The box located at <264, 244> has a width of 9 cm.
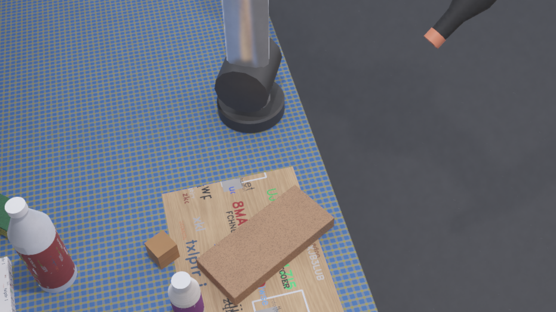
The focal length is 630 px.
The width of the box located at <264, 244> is 9 cm.
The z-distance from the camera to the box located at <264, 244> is 91 cm.
